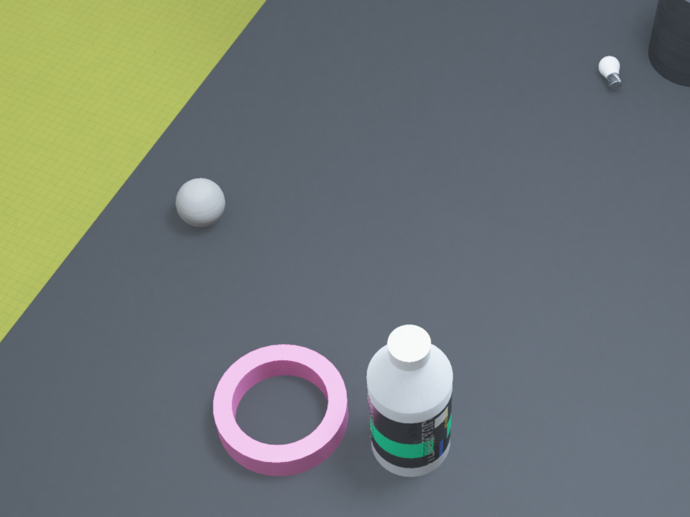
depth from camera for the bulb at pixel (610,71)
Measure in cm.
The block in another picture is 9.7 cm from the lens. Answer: 122.3 cm
